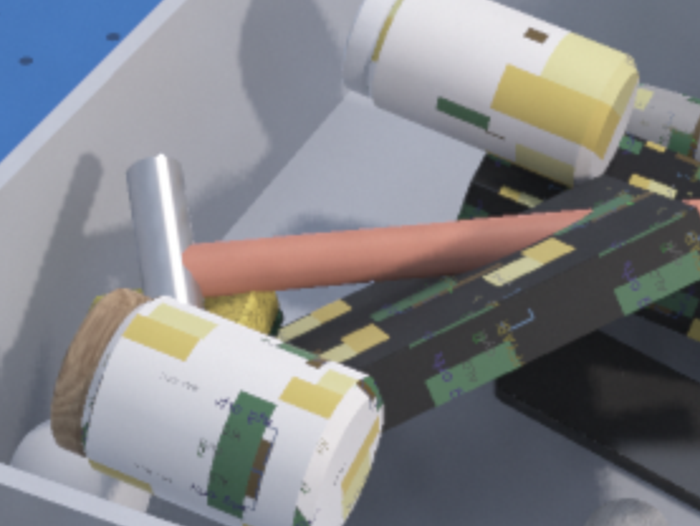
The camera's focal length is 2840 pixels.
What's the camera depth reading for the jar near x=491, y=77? ~1388 mm.
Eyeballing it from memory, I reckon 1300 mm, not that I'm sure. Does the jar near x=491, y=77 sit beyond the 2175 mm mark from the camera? No.
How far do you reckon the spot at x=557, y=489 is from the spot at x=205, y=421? ~281 mm.
